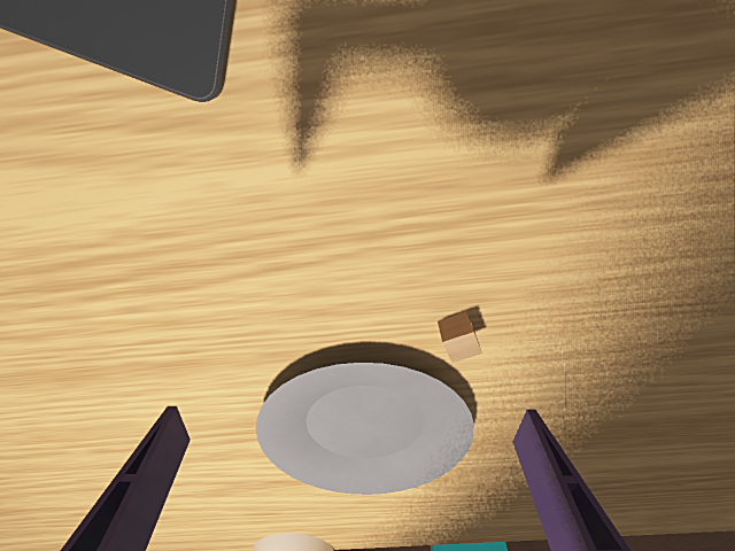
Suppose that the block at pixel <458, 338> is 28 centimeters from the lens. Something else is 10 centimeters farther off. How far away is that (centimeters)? 38
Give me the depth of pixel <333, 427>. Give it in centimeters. 37.2
